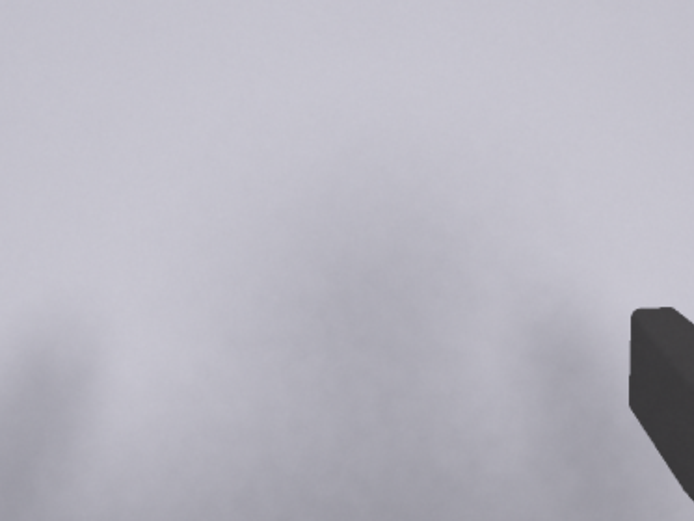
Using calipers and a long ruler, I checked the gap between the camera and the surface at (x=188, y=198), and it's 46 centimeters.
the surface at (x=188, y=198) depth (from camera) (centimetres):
46
